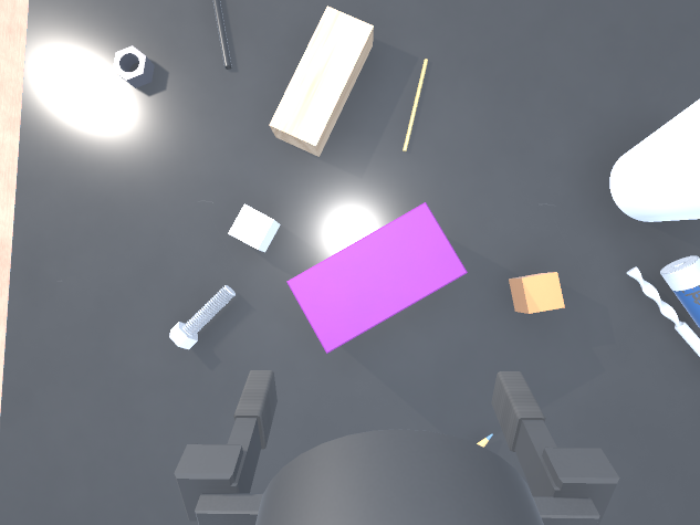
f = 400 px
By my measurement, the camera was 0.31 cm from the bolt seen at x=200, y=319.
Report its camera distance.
That 0.31 cm doesn't fit this picture. I'd estimate 0.311 m.

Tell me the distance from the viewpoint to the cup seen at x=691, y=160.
0.23 m

